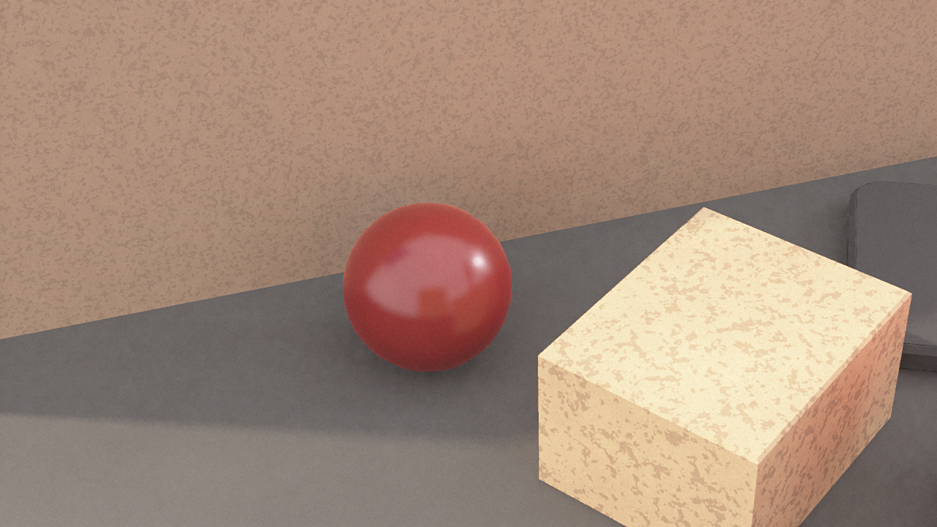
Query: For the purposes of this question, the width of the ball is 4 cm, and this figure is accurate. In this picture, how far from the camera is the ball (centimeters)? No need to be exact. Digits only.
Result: 38
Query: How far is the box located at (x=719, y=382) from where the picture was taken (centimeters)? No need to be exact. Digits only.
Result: 34
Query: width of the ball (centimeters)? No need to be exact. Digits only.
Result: 4
